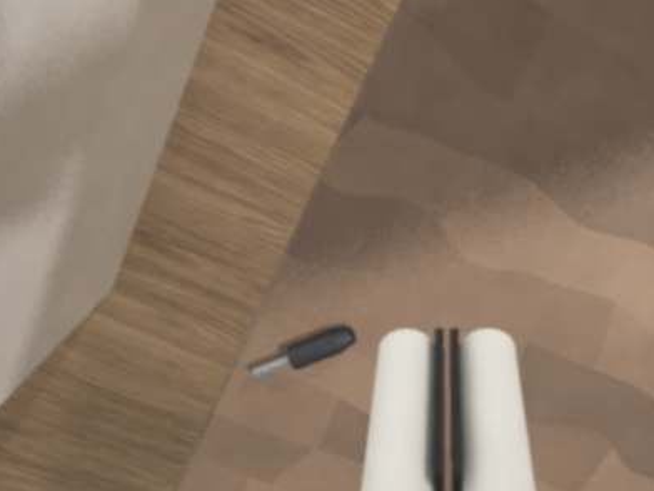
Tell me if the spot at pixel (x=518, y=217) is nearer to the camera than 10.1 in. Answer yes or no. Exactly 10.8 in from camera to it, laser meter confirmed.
No
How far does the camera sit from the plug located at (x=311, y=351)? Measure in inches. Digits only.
11.8
